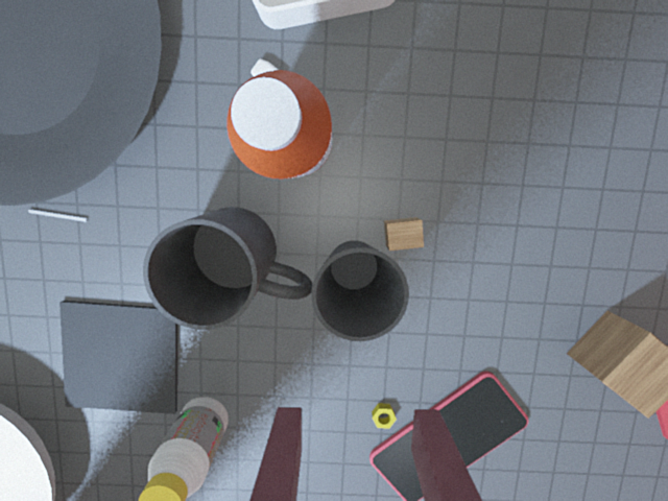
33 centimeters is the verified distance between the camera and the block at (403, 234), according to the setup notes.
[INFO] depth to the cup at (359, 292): 34.9 centimeters
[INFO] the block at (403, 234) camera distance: 33 centimeters
